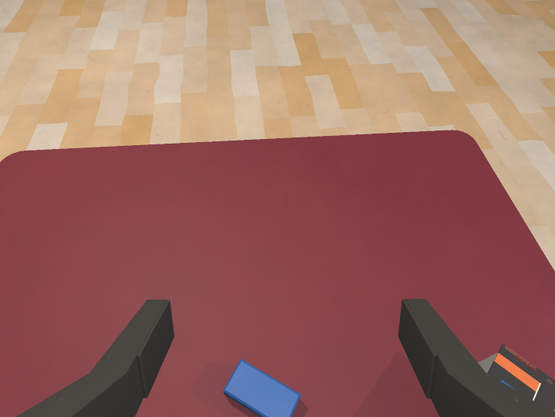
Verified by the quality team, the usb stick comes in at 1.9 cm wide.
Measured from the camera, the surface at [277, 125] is 31.1 cm away.
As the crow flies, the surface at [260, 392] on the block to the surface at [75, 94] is 30 cm.
